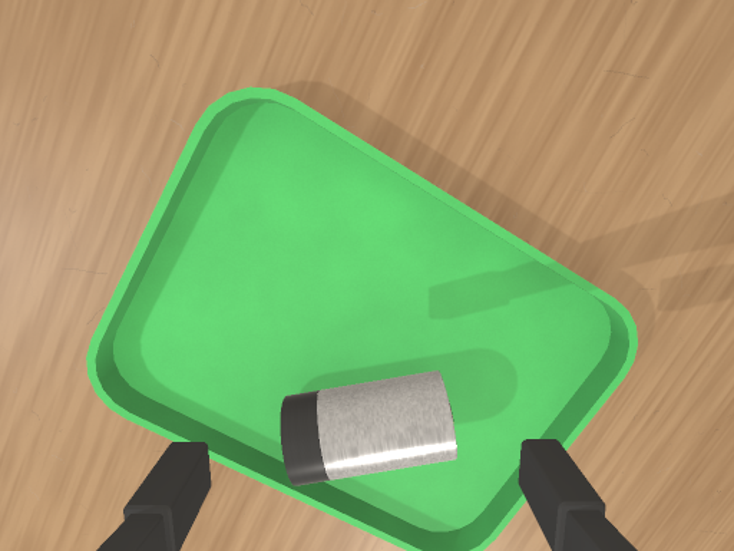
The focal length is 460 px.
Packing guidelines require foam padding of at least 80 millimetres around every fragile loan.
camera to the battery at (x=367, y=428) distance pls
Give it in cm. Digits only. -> 16
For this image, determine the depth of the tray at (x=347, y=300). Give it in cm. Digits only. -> 18
